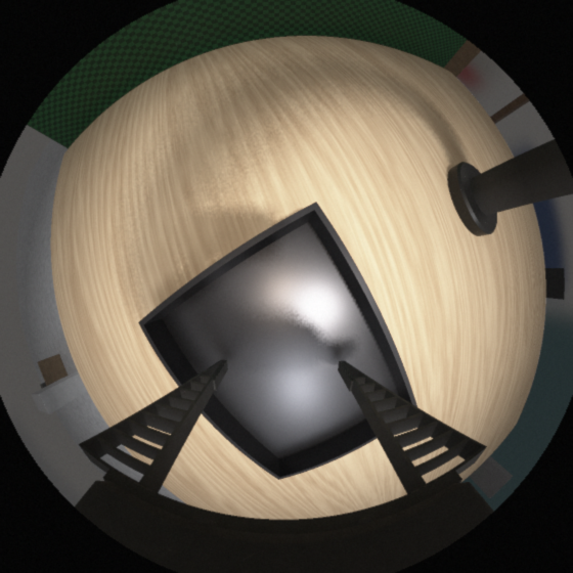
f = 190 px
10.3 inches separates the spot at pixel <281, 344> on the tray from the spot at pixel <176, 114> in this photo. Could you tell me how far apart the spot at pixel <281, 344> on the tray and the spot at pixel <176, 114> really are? 10.3 inches
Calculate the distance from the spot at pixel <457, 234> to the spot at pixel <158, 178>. approx. 11.8 inches
